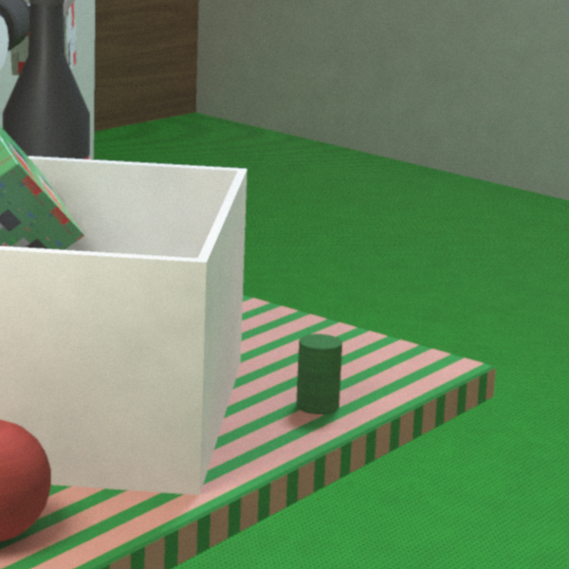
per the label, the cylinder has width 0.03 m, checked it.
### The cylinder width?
0.03 m.

